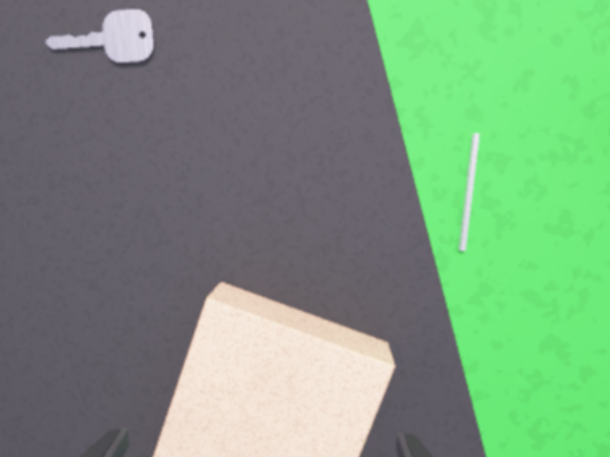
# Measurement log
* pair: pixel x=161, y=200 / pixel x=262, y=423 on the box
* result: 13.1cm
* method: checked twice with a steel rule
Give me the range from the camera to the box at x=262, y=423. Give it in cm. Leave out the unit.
26
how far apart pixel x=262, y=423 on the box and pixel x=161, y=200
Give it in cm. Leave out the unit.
13.1
